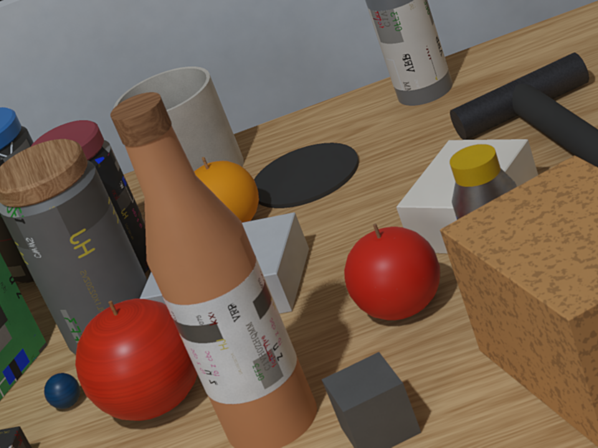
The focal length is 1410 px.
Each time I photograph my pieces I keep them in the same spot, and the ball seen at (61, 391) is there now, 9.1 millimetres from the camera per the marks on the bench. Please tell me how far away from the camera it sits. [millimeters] That 9.1 millimetres doesn't fit this picture. I'd estimate 963 millimetres.
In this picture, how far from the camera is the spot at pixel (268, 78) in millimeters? Maybe 1503 millimetres.
